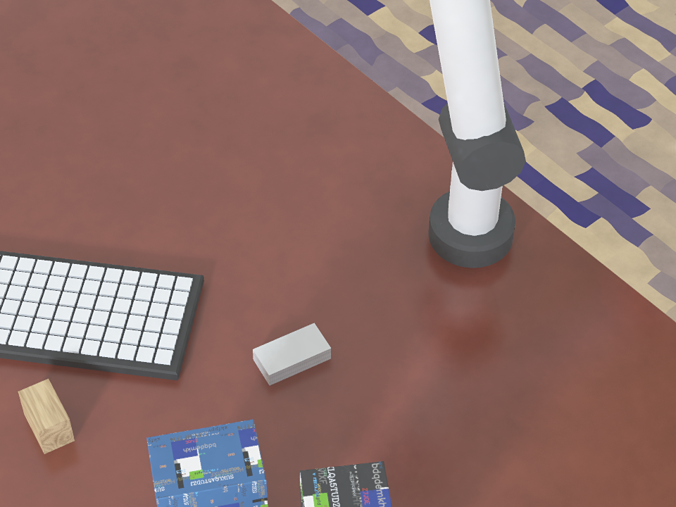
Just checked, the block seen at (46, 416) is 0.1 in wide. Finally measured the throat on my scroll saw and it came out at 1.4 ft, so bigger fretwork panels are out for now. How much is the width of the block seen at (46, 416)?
It looks closer to 0.1 ft, so I'd double-check that 0.1 in.
